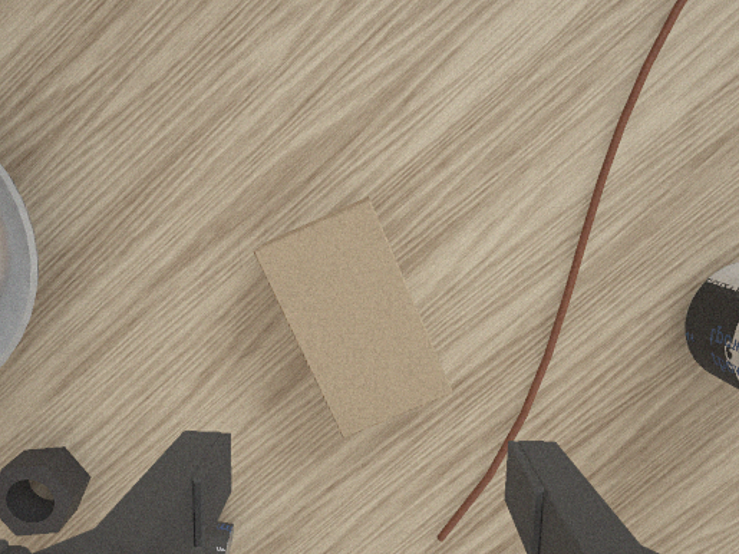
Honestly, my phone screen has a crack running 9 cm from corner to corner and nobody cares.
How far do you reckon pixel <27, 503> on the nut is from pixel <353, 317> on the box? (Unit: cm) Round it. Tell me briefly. ~21 cm
